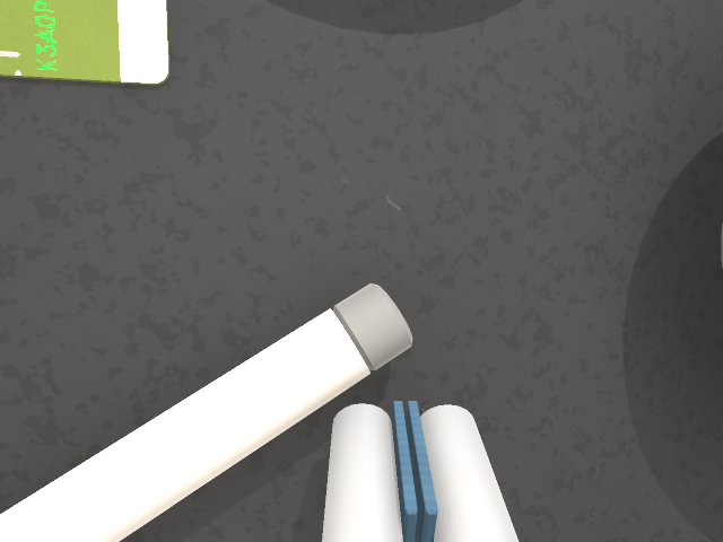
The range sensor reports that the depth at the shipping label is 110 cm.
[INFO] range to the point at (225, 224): 8.4 cm
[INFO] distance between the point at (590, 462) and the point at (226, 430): 9.7 cm
